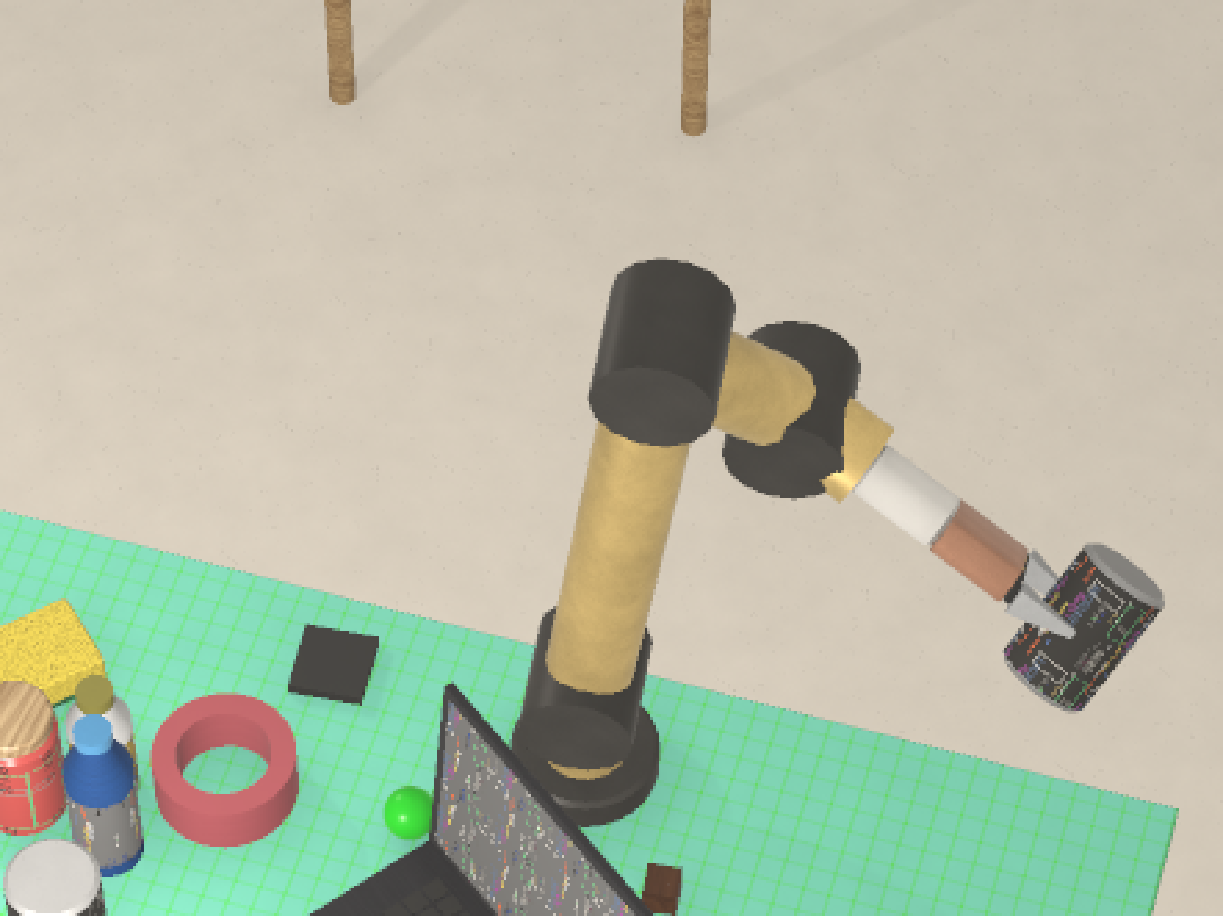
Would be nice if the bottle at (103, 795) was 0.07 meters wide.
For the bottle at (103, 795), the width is 0.05 meters.
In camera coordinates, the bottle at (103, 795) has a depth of 3.57 meters.
